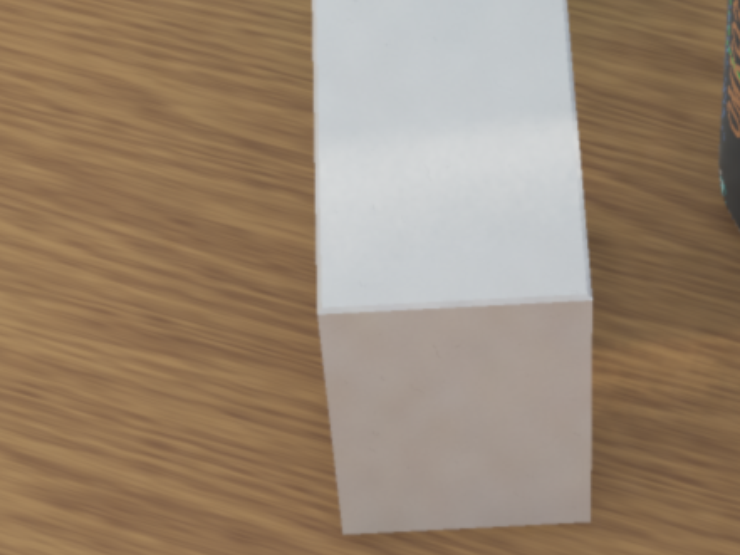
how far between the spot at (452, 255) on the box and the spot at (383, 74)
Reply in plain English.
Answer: Taking depth into account, the spot at (452, 255) on the box and the spot at (383, 74) are 4.4 centimeters apart.
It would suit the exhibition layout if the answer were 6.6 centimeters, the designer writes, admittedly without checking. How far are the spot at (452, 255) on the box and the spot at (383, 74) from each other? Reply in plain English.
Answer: The 3D distance between the spot at (452, 255) on the box and the spot at (383, 74) comes to 4.4 centimeters.
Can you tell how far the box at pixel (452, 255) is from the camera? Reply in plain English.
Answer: Seen from the camera, the box at pixel (452, 255) lies at a depth of 52.1 centimeters.
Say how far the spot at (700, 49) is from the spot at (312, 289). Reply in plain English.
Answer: As the crow flies, the spot at (700, 49) to the spot at (312, 289) is 10.2 centimeters.
